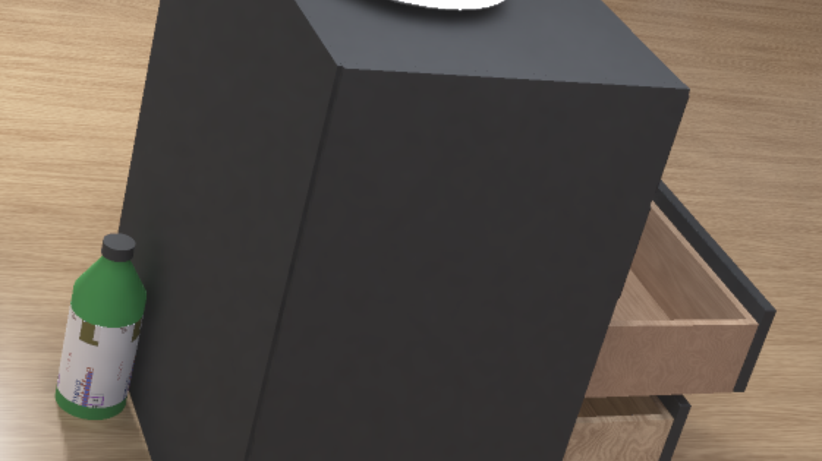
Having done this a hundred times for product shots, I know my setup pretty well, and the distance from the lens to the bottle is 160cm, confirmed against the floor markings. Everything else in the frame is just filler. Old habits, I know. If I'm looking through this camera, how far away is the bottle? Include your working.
Depth ≈ 160.0 cm (your figure)
There's nothing to calculate: the depth is 160.0 cm.
